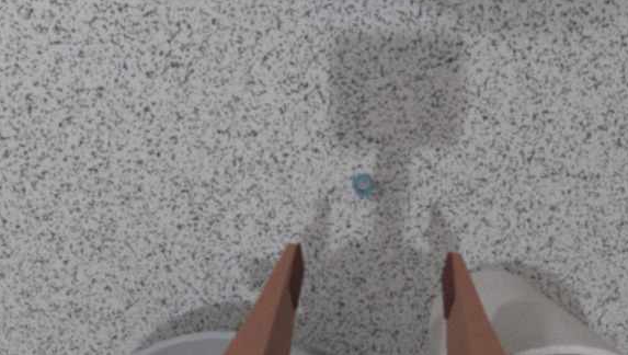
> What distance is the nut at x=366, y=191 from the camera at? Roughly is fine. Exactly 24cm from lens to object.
24cm
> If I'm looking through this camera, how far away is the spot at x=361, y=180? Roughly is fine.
24cm
